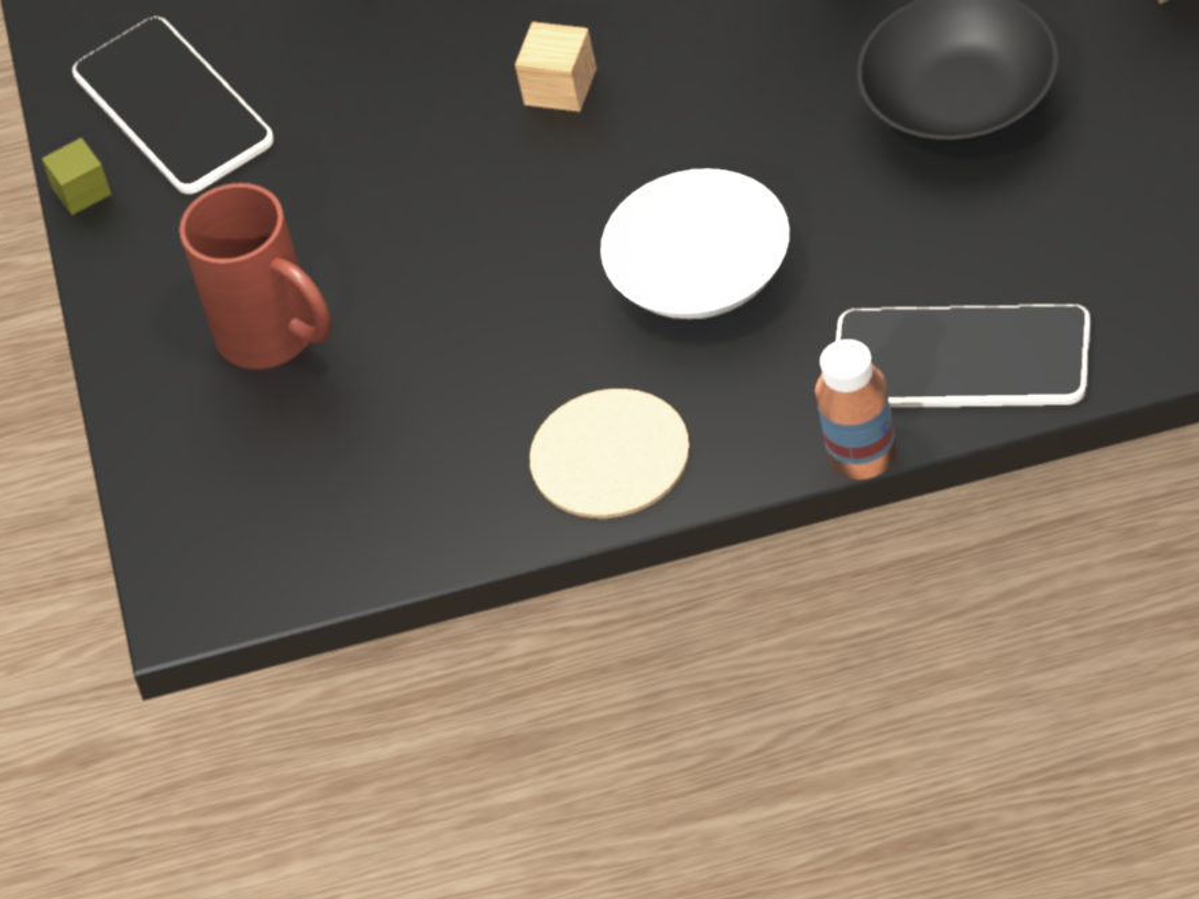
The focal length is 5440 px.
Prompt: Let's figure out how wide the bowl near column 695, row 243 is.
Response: 0.12 meters

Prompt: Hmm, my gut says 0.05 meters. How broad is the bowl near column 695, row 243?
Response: 0.12 meters

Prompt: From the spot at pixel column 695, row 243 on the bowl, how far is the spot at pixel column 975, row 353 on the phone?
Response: 0.21 meters

